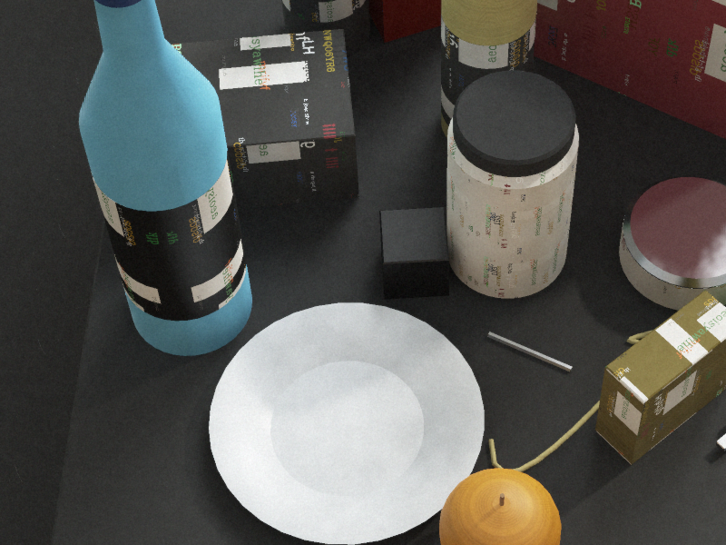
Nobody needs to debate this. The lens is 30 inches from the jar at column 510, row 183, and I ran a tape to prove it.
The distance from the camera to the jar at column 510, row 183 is 30 inches.
